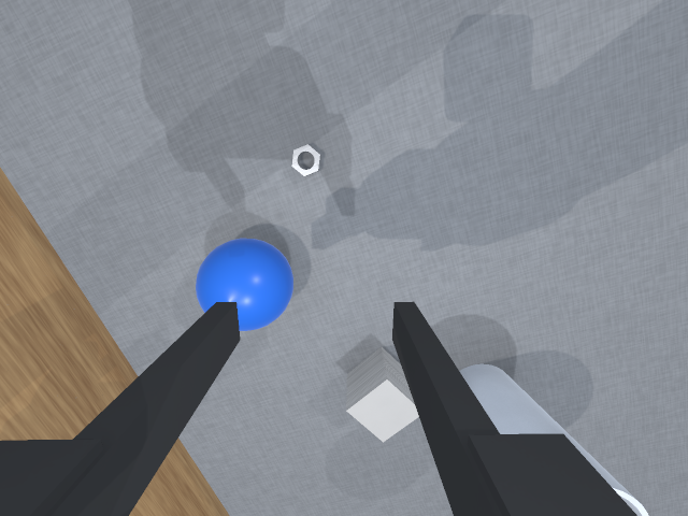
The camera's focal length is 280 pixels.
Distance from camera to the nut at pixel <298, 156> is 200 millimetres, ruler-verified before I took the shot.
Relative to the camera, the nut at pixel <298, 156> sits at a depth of 200 millimetres.
